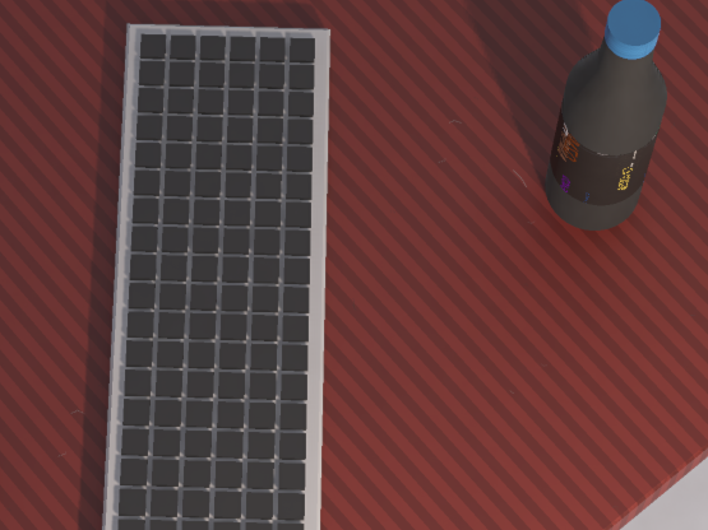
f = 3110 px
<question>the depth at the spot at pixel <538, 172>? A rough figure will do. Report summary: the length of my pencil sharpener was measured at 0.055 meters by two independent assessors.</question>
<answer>2 meters.</answer>
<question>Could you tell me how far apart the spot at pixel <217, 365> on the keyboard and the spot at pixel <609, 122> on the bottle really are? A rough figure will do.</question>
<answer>About 0.3 meters apart.</answer>
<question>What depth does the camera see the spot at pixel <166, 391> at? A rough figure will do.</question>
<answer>It's roughly 1.9 meters from the lens.</answer>
